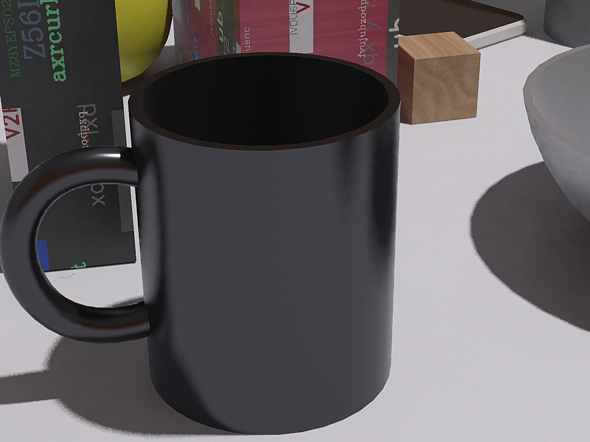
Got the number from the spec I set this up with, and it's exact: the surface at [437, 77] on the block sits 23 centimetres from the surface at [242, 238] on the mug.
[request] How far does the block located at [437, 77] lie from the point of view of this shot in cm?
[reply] The depth is 48.1cm.
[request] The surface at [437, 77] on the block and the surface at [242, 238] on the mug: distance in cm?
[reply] 23cm
